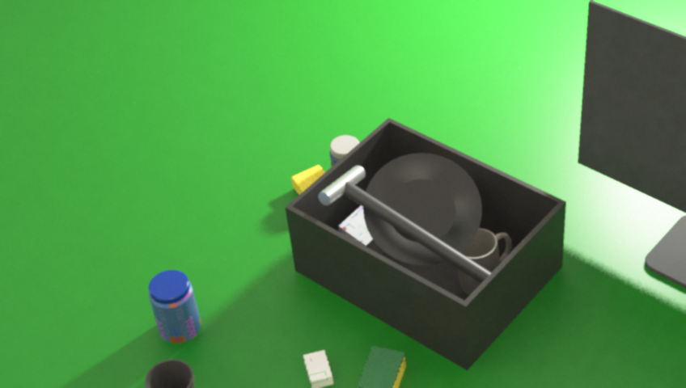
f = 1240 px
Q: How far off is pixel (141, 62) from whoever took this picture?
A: 2.85 m
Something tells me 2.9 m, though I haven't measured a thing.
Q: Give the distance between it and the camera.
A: 2.85 m
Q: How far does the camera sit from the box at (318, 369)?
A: 2.14 m
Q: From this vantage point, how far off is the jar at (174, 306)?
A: 2.17 m
